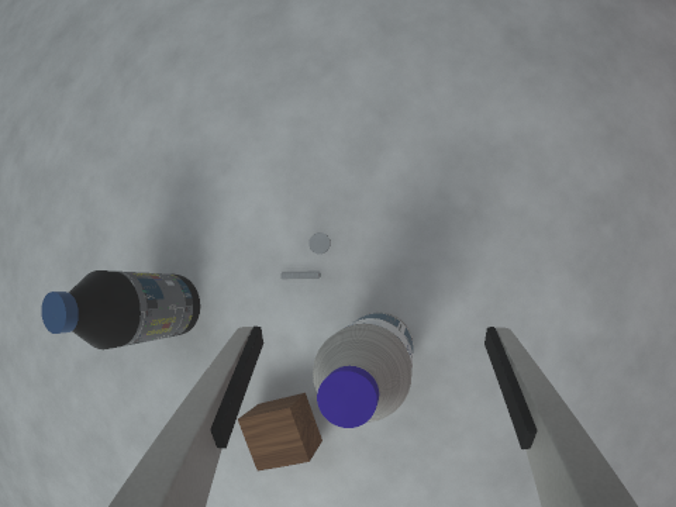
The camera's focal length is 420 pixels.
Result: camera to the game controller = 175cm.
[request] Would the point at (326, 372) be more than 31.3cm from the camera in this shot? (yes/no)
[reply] No
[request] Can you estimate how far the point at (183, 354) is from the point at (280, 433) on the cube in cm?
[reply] The distance is about 14.6cm.
